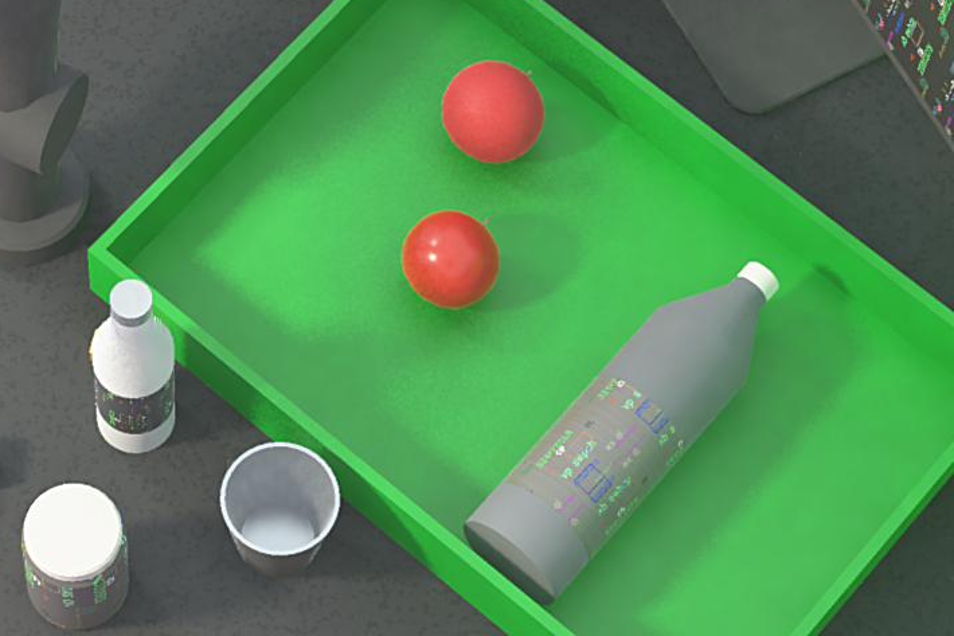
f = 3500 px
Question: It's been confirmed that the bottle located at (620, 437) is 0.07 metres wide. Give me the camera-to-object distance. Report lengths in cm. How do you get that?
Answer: Actual size ≈ 7.0 cm (as stated)
Endpoints: (590, 383), (677, 460)
Size in the image = √((677 - 590)² + (460 - 383)²) = 116 px
Distance = focal length · actual size / size in the image = 3500 · 7.0 / 116 = 211.2 cm
